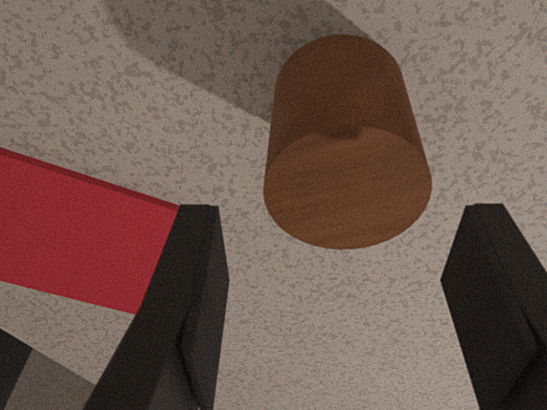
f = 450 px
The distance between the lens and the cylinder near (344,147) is 4in.
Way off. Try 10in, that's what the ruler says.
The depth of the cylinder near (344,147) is 10in.
